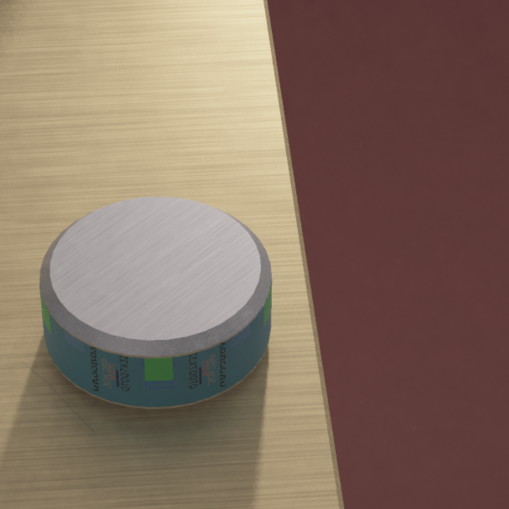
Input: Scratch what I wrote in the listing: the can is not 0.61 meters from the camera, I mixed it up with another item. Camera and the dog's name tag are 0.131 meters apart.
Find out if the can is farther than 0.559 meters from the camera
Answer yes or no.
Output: yes
